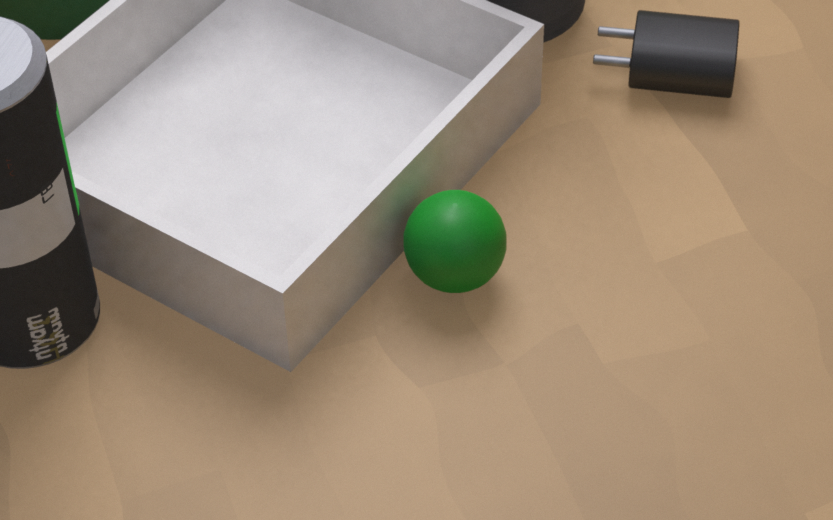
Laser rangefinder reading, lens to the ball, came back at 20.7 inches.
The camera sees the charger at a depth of 23.4 inches.
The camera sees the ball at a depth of 20.7 inches.
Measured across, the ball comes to 1.2 inches.
